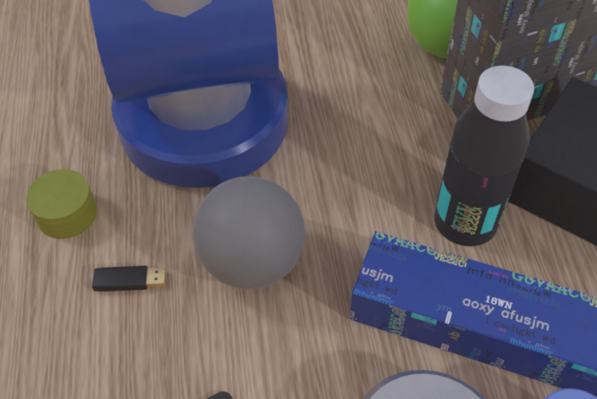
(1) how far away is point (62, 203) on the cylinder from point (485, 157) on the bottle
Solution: ~10.8 inches
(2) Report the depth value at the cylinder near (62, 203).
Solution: ~19.3 inches
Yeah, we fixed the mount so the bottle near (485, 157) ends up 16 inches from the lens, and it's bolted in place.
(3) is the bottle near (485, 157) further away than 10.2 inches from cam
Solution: Yes
